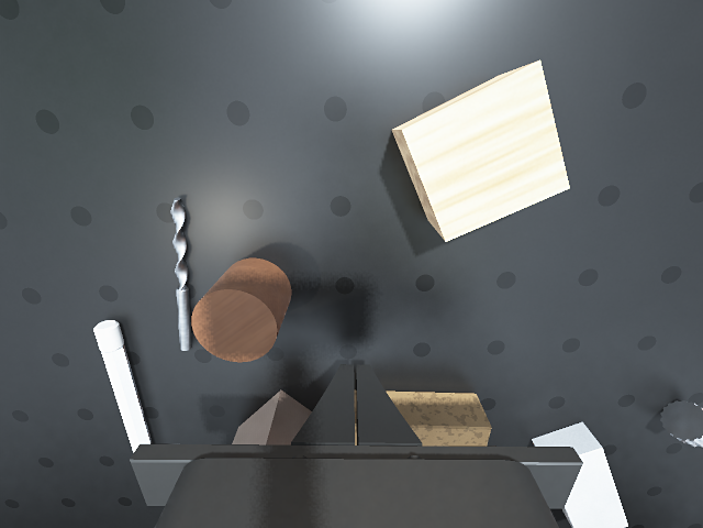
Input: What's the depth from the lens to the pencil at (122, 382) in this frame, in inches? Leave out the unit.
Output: 6.1
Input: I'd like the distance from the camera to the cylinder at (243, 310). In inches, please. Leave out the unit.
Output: 4.6
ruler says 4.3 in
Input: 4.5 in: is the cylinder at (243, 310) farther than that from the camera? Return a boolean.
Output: False
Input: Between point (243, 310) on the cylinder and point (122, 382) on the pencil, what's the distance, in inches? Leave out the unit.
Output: 3.3
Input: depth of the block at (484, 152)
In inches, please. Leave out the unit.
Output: 3.6
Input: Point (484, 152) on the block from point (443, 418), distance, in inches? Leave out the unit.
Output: 4.3
